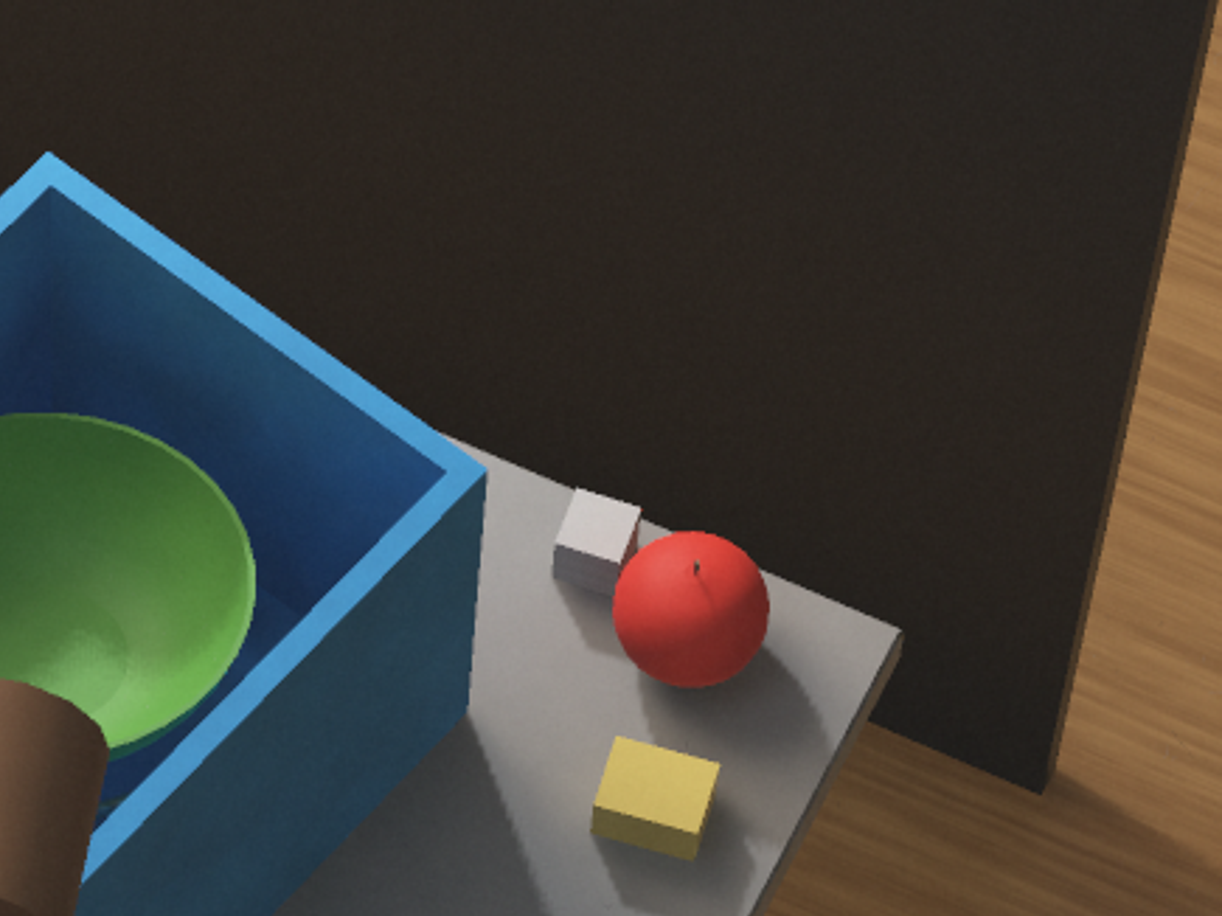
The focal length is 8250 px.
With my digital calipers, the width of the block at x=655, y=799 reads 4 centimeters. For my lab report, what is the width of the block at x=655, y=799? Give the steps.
Actual size ≈ 4.0 cm, as given
There's nothing to calculate: the width is 4.0 cm.
